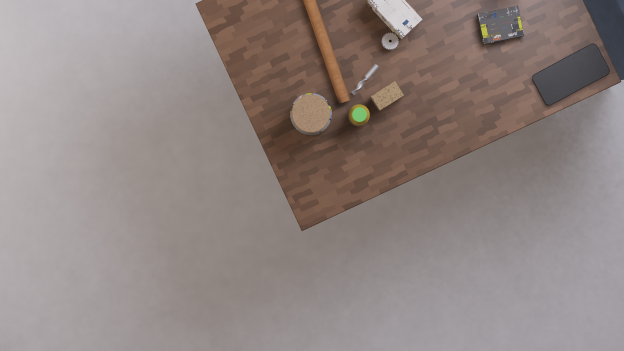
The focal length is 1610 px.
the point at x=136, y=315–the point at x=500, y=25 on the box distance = 4 ft.
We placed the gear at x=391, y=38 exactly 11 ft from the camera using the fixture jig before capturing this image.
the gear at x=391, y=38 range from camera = 11 ft.
